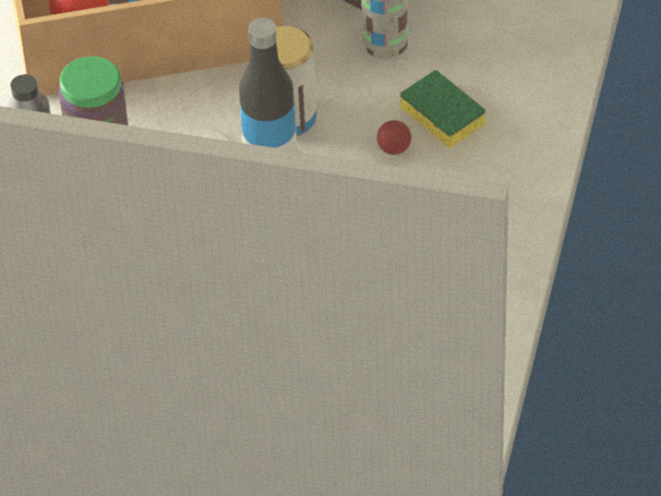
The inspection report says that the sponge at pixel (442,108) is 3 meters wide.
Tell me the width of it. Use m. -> It looks closer to 0.06 meters, so I'd double-check that 3 meters.
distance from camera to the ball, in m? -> Estimated at 3.67 meters.
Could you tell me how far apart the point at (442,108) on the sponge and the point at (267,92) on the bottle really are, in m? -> ~0.25 meters
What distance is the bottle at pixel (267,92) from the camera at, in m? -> The bottle at pixel (267,92) sits about 3.56 meters away.
